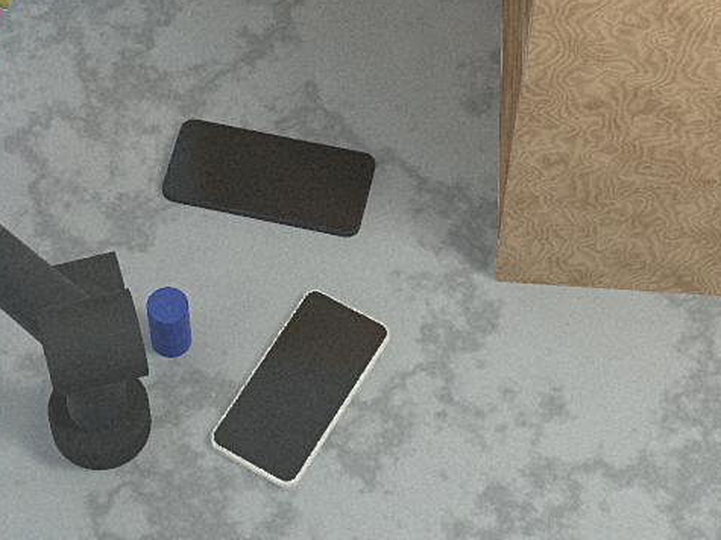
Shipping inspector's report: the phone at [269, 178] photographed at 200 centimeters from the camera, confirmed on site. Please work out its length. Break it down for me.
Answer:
Depth ~ 200.0 cm (as stated)
Endpoints: (171, 158), (366, 197)
Apparent size = sqrt((366 - 171)**2 + (197 - 158)**2) = 199 px
Focal length ~ 2190 px
Physical size = depth * apparent size / focal length = 200.0 * 199 / 2190 = 18.2 cm
